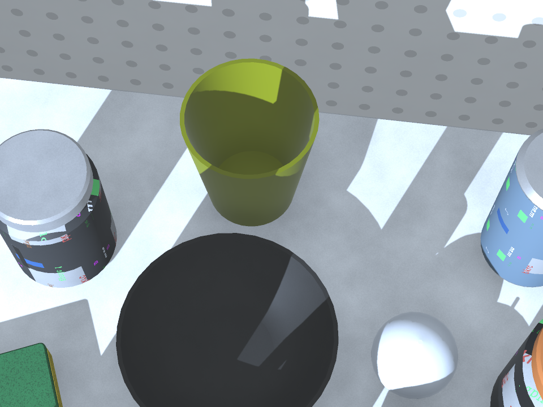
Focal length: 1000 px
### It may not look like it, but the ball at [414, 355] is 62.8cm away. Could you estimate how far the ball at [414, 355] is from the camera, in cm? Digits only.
62.8

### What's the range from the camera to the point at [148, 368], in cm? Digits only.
66.2

